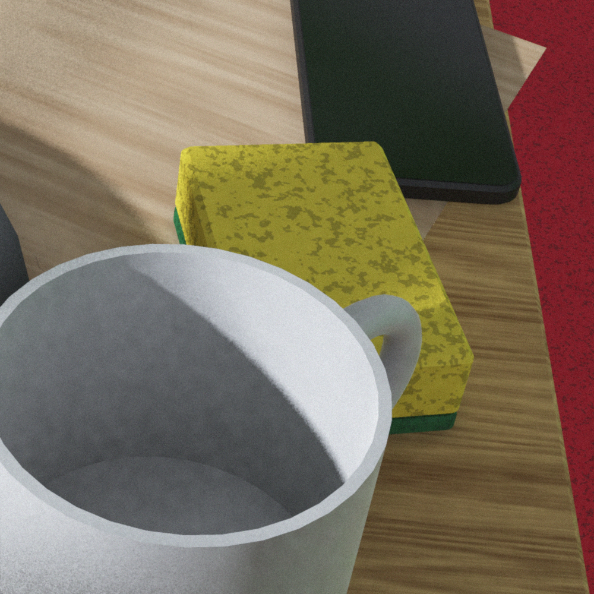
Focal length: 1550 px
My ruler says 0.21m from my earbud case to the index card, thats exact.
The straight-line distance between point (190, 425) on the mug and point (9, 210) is 0.119m.
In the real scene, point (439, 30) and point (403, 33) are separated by 0.015m, point to point.
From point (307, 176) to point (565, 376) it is 1.134m.
